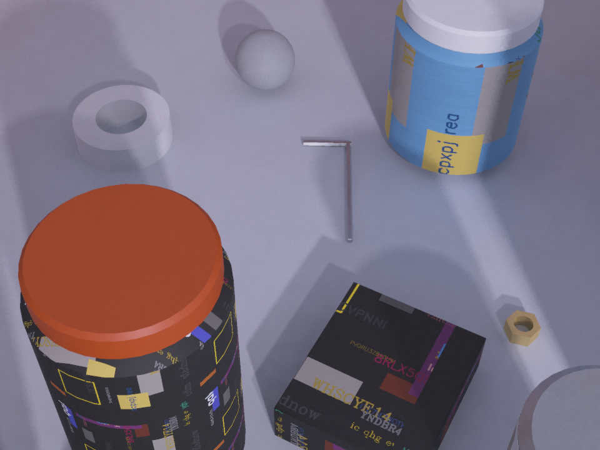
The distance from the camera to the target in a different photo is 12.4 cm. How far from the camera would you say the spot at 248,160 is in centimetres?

57.9

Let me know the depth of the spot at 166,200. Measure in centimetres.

35.9

